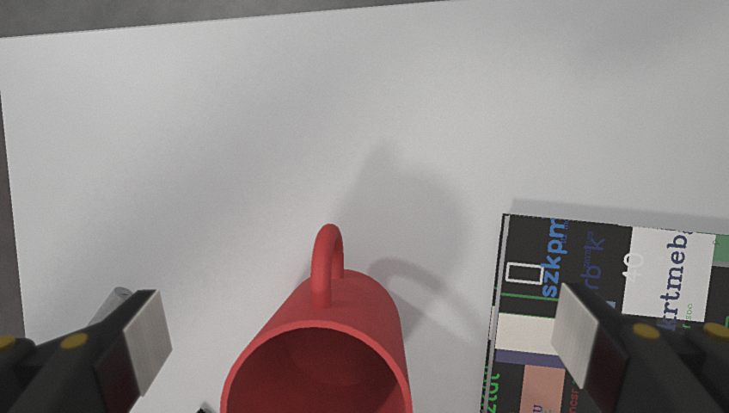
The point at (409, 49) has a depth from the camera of 0.28m.
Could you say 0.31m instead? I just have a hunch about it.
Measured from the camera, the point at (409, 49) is 0.28m away.
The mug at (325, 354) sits 0.28m from the camera.
